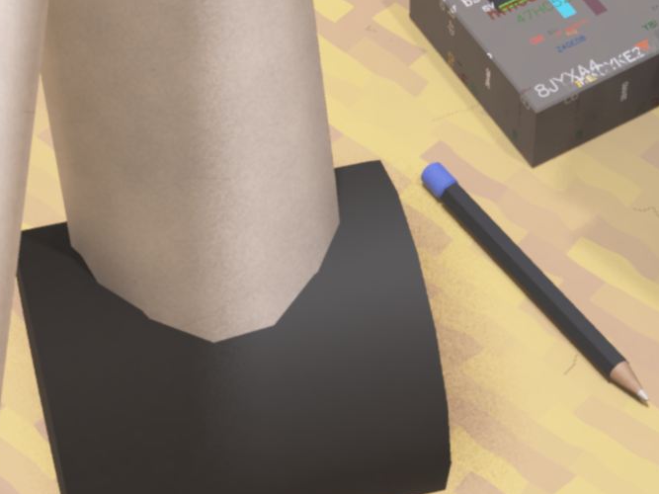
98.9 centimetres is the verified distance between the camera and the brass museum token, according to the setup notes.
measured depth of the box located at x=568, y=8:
91.5 centimetres
